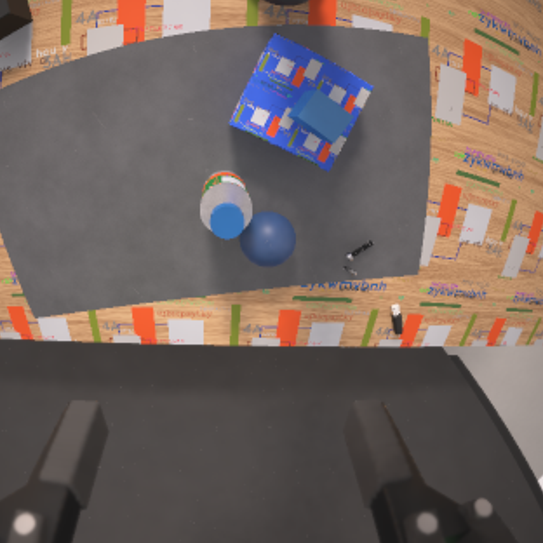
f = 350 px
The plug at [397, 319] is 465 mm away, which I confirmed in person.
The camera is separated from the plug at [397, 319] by 465 mm.
